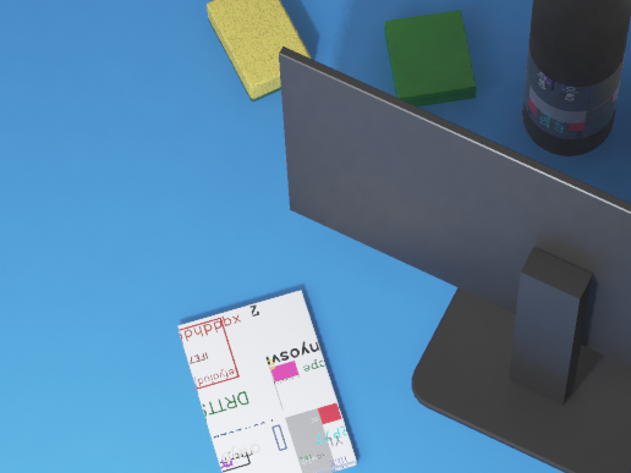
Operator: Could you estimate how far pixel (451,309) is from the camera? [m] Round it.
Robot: 2.9
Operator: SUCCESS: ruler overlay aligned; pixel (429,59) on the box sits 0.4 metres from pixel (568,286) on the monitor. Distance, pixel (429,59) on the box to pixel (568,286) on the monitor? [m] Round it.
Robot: 0.4
